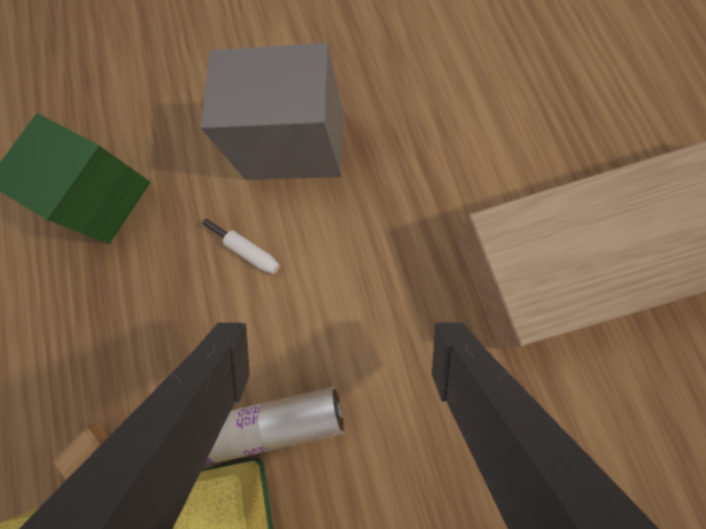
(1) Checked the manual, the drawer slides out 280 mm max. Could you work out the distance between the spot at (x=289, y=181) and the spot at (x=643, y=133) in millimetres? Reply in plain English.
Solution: Roughly 189 mm in a straight line.
